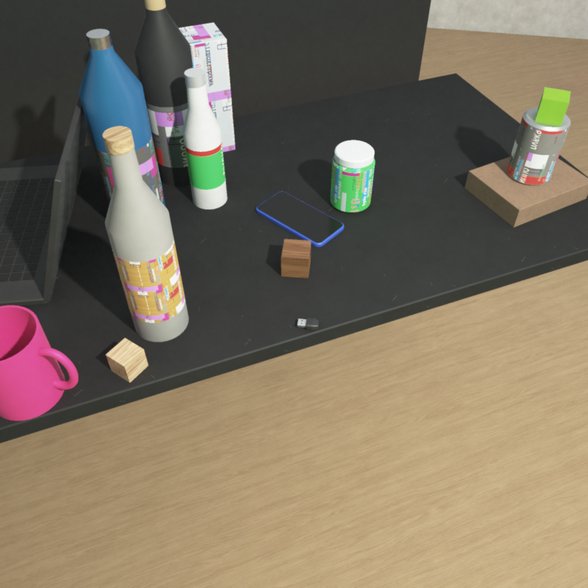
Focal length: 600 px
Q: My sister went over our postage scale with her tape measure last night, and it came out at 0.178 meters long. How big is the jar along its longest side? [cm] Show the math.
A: Depth ≈ 99.6 cm
Endpoints: (350, 212), (354, 140)
Size in the image = √((354 − 350)² + (212 − 140)²) = 72 px
Actual size = depth × size in the image ÷ focal length = 99.6 × 72 ÷ 600 = 12.0 cm
